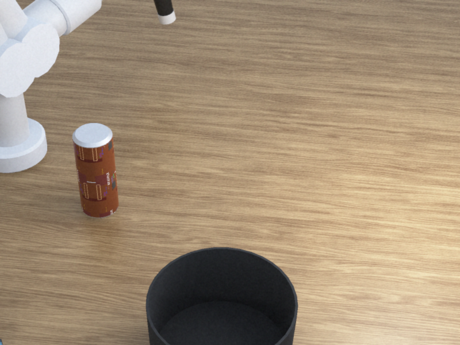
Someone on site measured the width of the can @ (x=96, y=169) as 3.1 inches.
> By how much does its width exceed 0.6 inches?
2.5 inches
